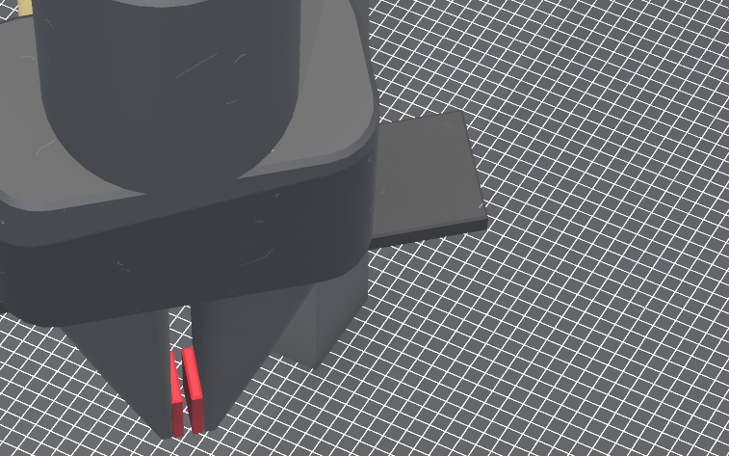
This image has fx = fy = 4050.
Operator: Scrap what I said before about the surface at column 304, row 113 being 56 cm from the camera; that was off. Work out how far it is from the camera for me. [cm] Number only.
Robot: 71.2
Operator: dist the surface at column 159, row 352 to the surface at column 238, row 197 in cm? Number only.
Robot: 8.1
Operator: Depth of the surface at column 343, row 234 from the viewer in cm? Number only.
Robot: 73.9
